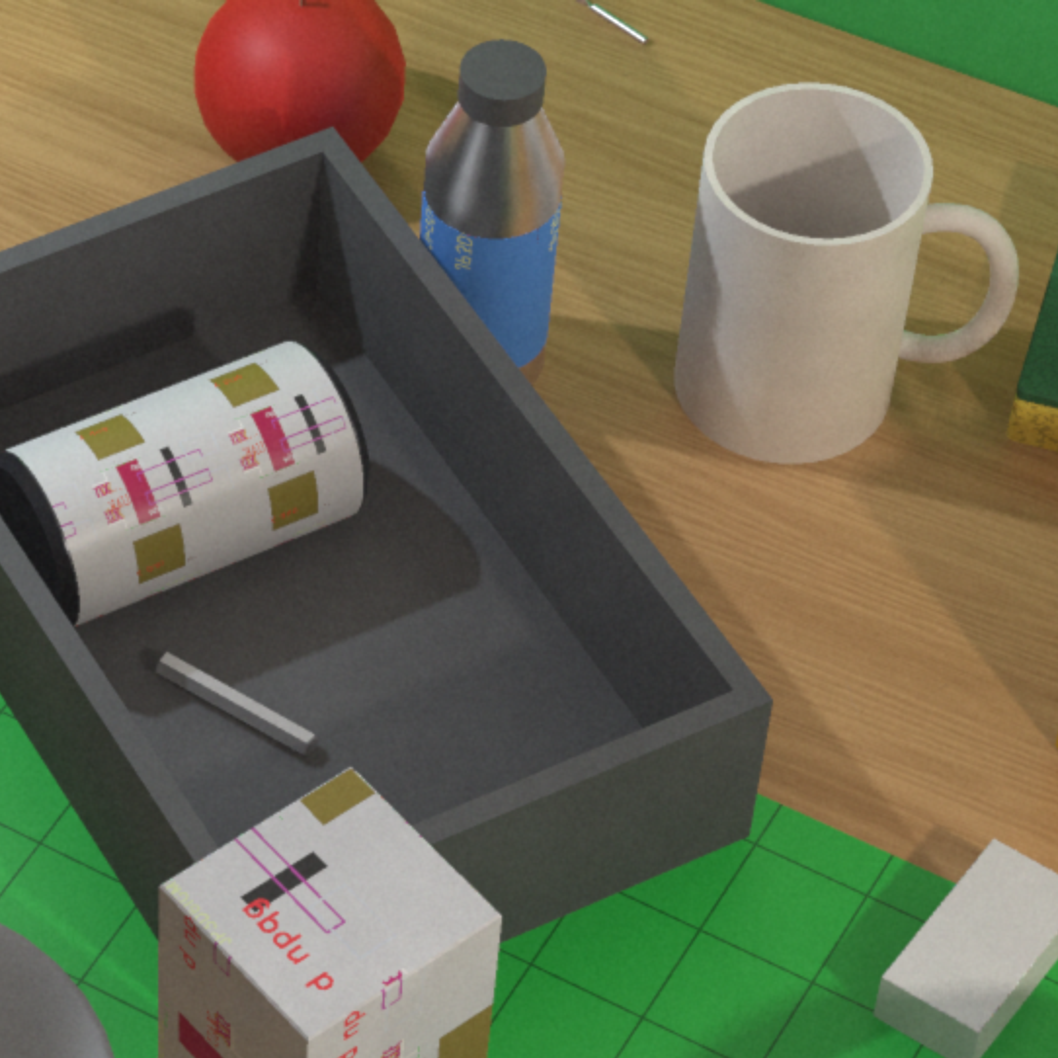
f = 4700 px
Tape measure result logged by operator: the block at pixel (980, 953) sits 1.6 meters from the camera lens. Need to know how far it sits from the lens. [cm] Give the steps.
Depth = 160.0 cm, as given
There's nothing to calculate: the depth is 160.0 cm.
